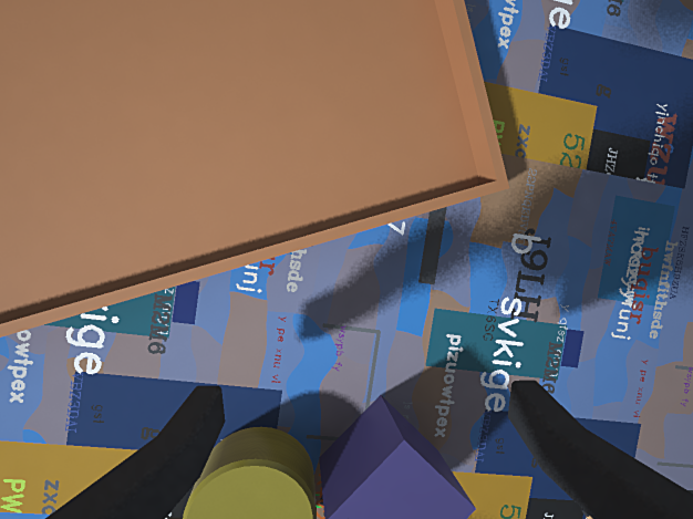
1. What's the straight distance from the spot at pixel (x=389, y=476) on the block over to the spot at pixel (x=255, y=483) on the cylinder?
4.1 centimeters
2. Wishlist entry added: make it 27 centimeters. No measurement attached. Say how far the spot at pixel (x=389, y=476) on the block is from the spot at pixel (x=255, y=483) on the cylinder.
4.1 centimeters
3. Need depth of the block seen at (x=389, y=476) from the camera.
11.3 centimeters
